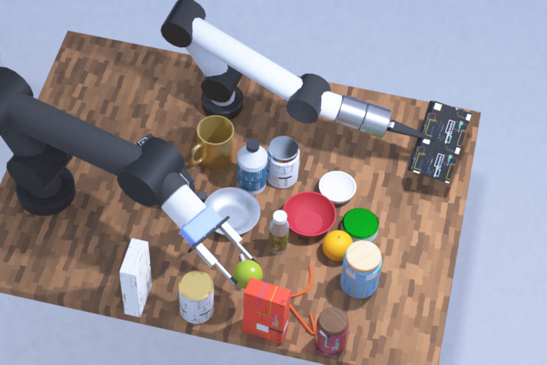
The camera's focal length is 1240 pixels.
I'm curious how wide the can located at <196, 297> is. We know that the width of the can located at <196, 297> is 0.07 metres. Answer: 0.07 metres
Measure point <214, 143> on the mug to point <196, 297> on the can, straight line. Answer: 0.49 metres
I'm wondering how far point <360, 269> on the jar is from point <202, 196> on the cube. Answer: 0.43 metres
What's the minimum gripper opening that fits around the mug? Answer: 0.09 metres
